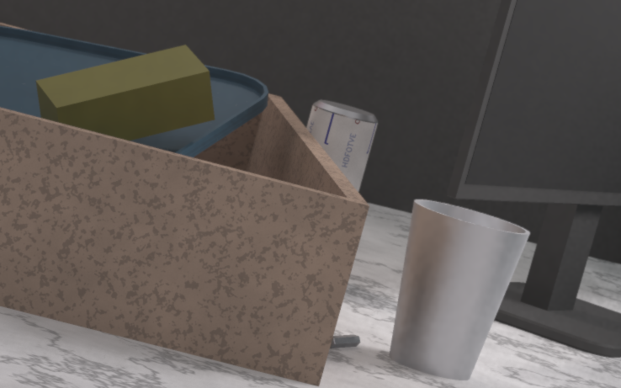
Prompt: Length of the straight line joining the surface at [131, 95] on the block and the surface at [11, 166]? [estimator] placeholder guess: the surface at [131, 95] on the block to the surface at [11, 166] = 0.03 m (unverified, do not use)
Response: approx. 0.24 m

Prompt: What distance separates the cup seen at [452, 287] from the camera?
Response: approx. 2.16 m

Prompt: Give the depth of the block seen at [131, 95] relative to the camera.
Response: approx. 2.19 m

